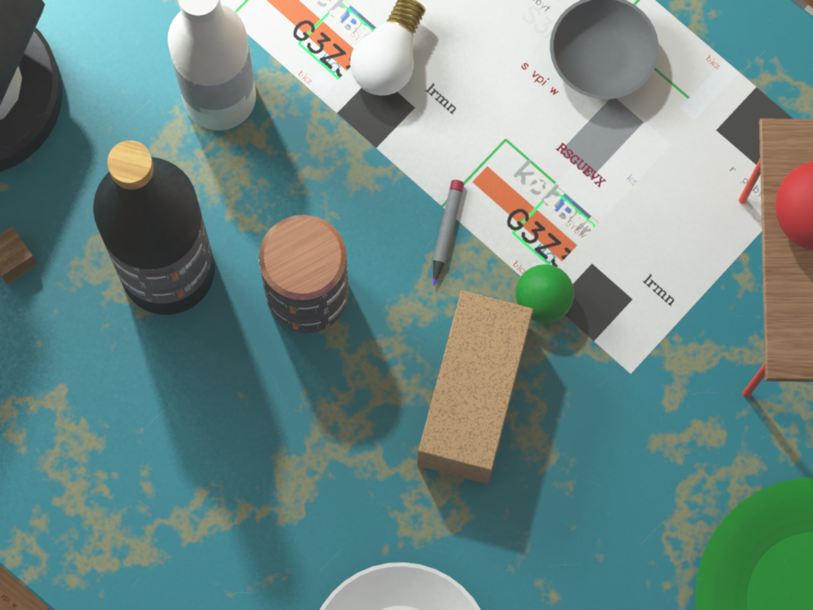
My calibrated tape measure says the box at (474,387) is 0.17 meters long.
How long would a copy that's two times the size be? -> 0.34 meters
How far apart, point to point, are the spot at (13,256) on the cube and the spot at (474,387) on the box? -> Approximately 0.46 meters
